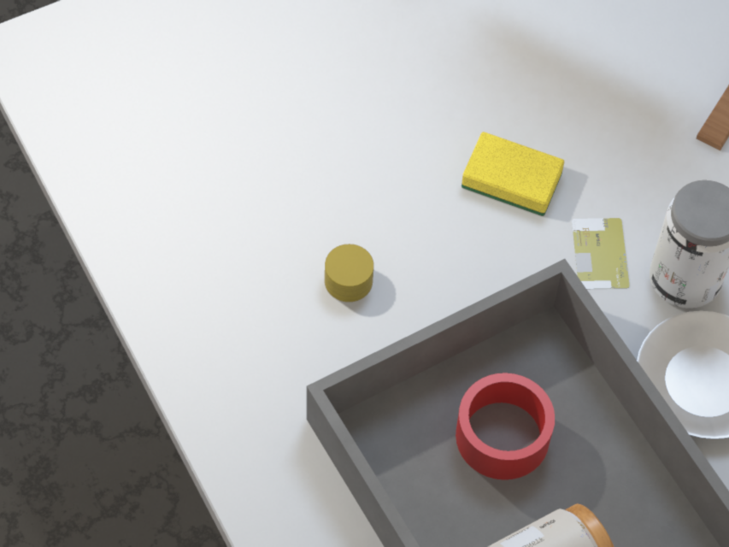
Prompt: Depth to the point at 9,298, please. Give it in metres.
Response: 3.13 meters

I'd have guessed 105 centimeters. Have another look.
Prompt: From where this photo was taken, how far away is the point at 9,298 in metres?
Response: 3.13 meters

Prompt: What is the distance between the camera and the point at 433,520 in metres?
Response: 2.01 meters

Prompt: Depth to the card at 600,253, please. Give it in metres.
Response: 2.16 meters

